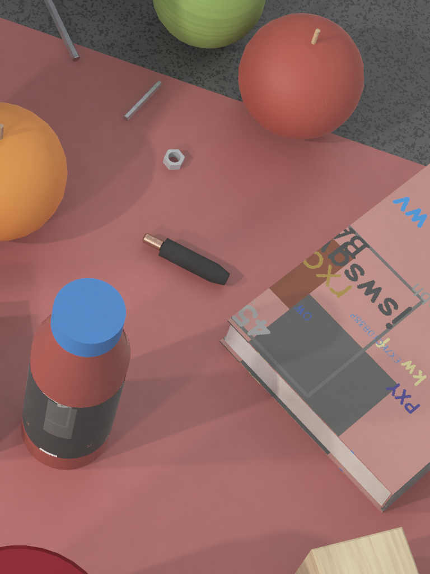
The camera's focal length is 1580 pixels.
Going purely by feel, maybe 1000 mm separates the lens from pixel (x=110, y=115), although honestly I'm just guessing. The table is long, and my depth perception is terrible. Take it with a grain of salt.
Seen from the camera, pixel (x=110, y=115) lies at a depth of 844 mm.
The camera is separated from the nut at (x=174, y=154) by 836 mm.
